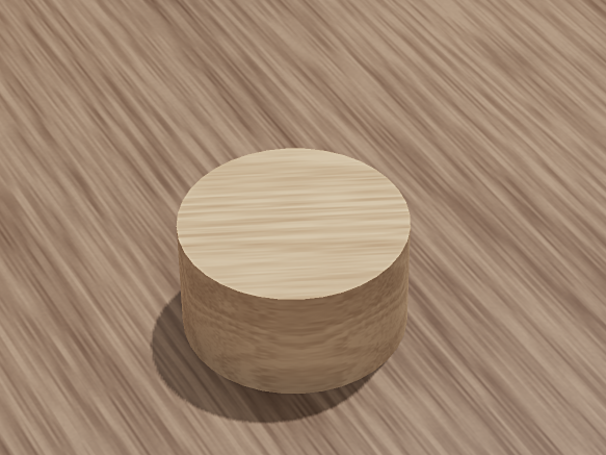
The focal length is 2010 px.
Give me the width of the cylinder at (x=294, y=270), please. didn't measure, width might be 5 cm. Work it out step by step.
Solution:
Depth ~ 32.9 cm
Edge pixels: (180, 271), (407, 271)
Apparent size = 407 - 180 = 227 px
Real size = depth * apparent size / focal length = 32.9 * 227 / 2010 = 3.7 cm
